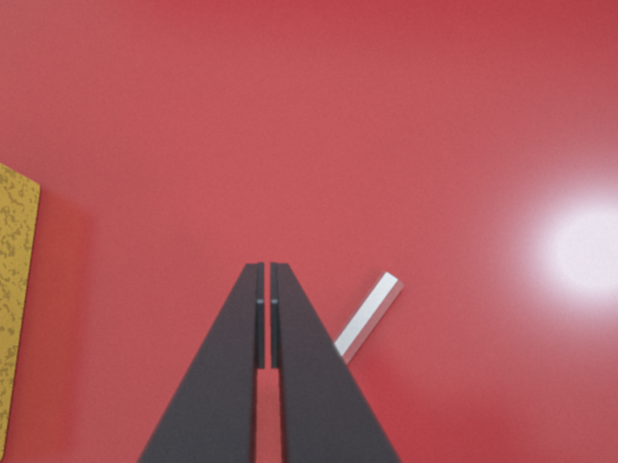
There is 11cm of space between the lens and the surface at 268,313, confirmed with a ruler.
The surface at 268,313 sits 11cm from the camera.
